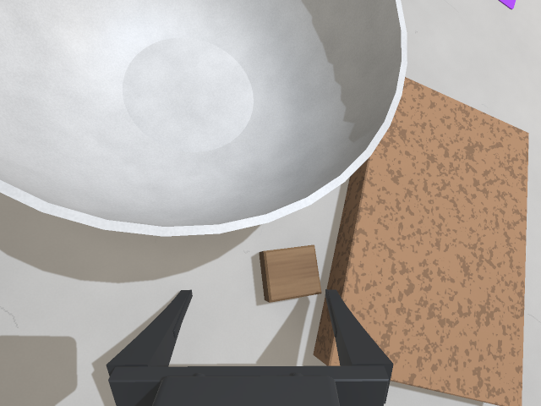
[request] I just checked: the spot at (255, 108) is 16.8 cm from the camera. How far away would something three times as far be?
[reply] 50.4 cm.
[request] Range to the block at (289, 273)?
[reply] About 14.3 cm.
